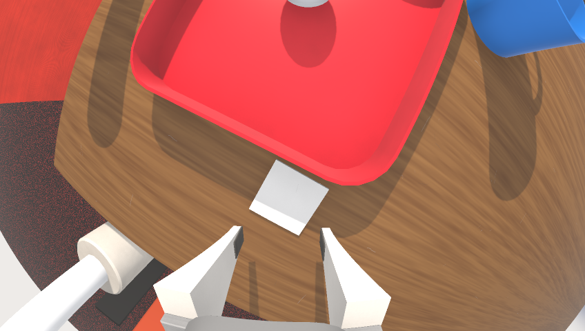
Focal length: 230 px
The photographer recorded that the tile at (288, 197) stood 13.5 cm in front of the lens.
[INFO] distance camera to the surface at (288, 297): 15.4 cm.
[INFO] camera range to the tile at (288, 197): 13.5 cm.
